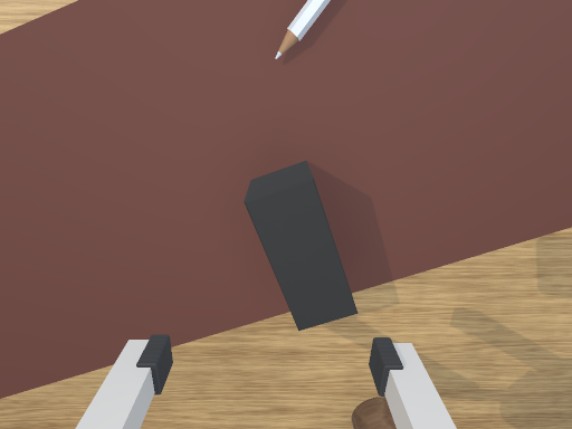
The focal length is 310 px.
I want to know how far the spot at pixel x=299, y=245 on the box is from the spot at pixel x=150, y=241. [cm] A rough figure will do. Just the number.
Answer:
10
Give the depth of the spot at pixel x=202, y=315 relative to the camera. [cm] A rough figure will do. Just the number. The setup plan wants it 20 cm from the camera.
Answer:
22
